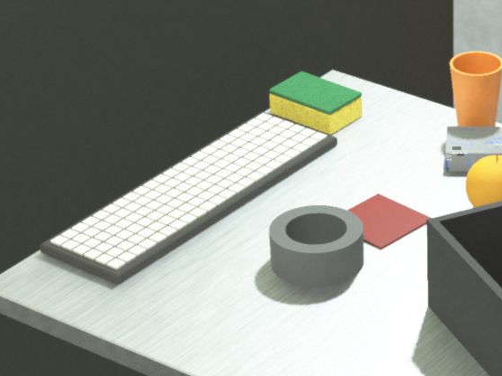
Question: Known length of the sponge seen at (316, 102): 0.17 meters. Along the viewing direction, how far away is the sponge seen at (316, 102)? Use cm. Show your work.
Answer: Actual size = 17.0 cm, as given
Edges: (273, 87), (358, 118)
Size in the image = sqrt((358 - 273)^2 + (118 - 87)^2) = 90 px
Focal length: about 2210 px
Depth = focal length * actual size / size in the image = 2210 * 17.0 / 90 = 417.4 cm
